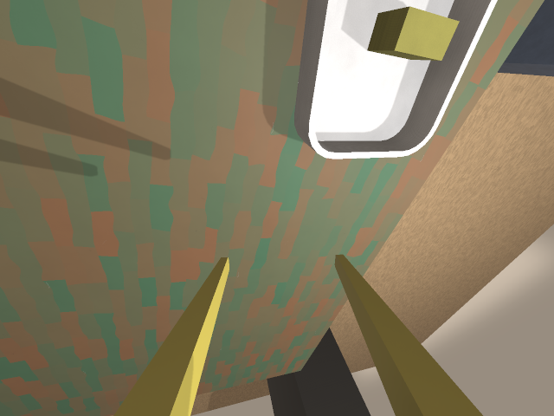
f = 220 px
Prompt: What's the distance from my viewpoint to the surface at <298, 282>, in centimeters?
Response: 42.3

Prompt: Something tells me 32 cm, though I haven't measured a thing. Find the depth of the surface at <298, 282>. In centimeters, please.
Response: 42.3

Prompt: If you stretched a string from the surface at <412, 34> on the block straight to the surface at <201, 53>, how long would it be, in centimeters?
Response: 18.2

